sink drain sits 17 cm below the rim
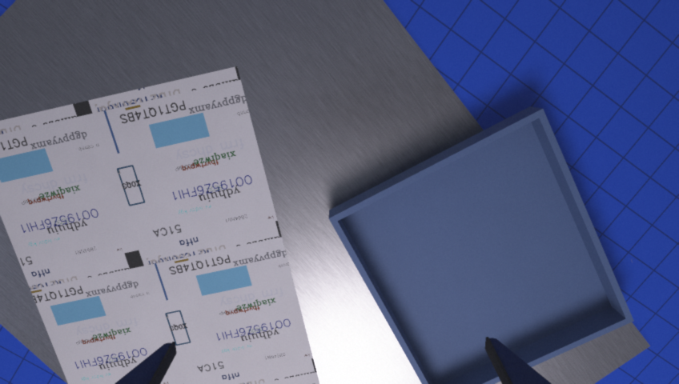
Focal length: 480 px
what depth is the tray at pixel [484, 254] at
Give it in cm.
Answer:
Around 37.9 centimetres.
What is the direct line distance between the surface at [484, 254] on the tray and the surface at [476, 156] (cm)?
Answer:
It's about 8 centimetres.
